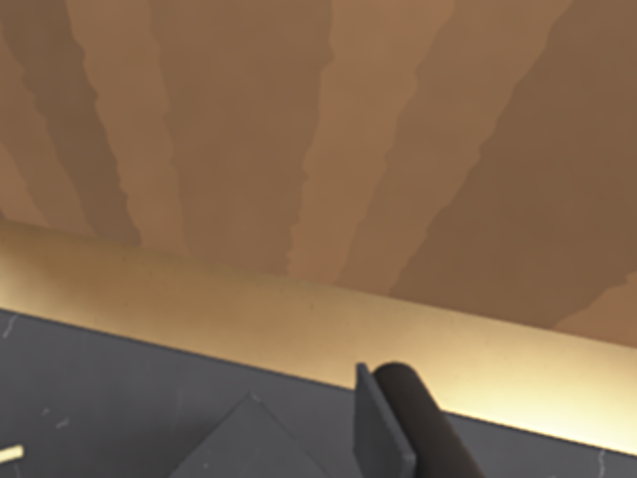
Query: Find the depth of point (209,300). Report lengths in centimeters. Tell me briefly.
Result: The camera sees point (209,300) at a depth of 103 cm.
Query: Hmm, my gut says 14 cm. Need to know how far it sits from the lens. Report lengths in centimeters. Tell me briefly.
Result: The camera sees point (209,300) at a depth of 103 cm.
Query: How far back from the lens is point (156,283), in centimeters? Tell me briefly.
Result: Measured from the camera, point (156,283) is 102 cm away.
